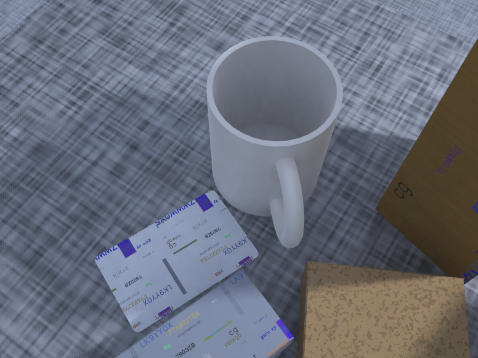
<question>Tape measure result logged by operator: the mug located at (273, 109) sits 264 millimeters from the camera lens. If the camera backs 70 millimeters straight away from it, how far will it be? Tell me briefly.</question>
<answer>That comes to 334 millimeters.</answer>
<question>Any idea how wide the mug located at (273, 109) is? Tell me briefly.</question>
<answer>Edge to edge, the mug located at (273, 109) spans 52 millimeters.</answer>
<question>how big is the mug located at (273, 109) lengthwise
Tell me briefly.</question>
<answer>Along its longest axis, the mug located at (273, 109) measures 84 millimeters.</answer>
